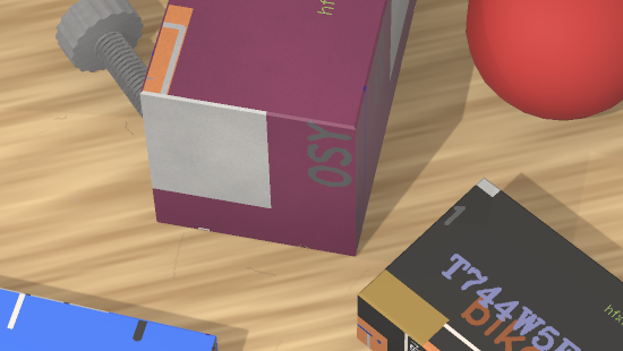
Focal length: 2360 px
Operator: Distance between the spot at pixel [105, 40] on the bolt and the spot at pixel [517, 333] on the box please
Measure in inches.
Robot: 7.2
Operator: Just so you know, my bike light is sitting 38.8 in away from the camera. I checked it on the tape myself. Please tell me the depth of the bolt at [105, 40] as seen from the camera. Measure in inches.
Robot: 32.3
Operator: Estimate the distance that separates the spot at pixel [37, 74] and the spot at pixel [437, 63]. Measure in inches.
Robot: 5.6
